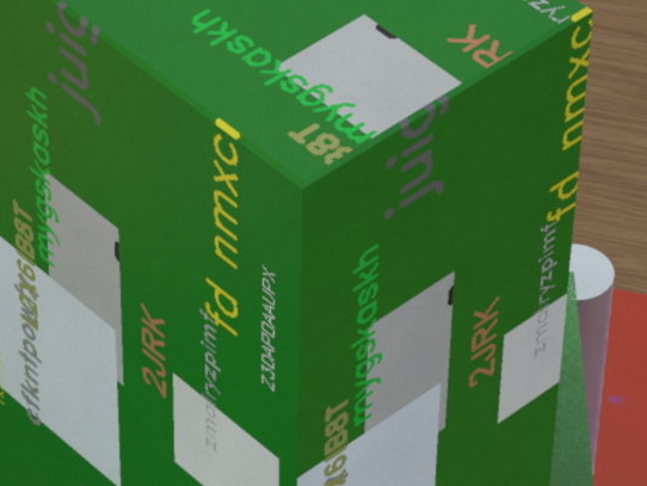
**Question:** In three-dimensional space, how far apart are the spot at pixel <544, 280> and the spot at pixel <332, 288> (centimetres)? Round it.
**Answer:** 6cm.

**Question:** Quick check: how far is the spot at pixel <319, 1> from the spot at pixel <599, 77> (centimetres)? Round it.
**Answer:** 171cm.

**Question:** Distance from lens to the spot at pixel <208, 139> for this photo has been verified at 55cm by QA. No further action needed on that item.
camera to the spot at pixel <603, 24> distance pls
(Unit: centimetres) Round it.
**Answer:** 229cm.

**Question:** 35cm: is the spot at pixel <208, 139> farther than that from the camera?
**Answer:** Yep.

